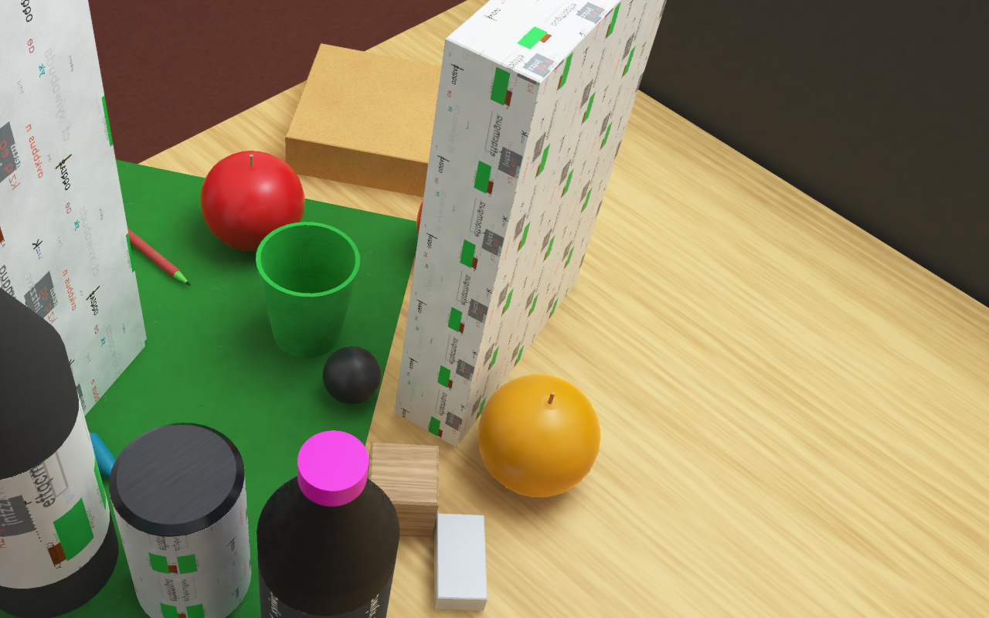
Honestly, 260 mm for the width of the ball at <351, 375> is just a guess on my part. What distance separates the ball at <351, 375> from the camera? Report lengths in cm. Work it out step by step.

Actual size ≈ 3.8 cm
Edge pixels: (323, 375), (380, 375)
Size in pixels = 380 − 323 = 57 px
Focal length ≈ 1000 px
Depth = focal length × actual size / size in pixels = 1000 × 3.8 / 57 = 66.7 cm
